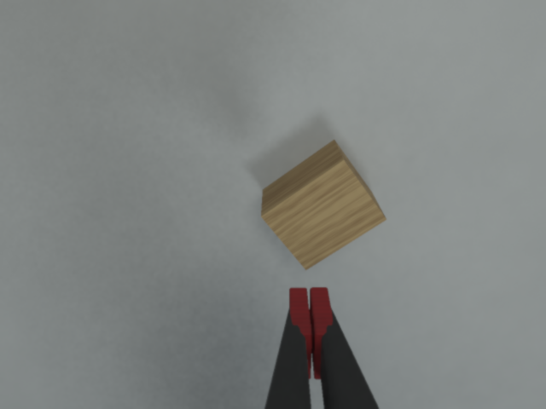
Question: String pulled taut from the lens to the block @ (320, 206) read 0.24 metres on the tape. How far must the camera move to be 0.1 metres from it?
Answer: 0.14 metres.

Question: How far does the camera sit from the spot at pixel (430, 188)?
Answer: 0.278 metres.

